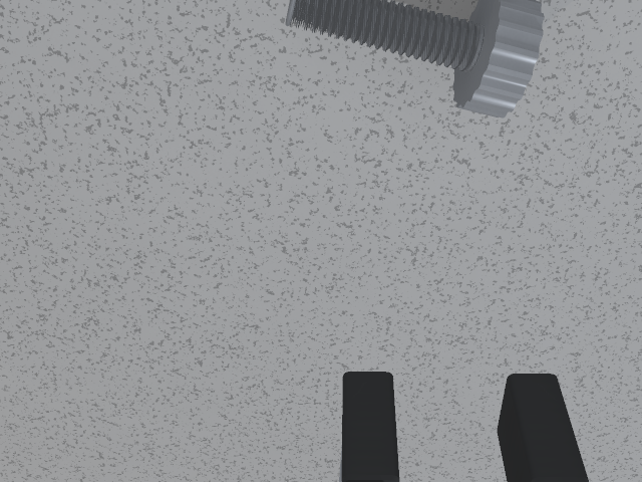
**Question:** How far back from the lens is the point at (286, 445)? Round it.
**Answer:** 39 centimetres

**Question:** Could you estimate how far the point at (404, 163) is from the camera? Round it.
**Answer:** 28 centimetres

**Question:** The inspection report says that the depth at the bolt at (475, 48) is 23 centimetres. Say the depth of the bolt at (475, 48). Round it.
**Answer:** 23 centimetres

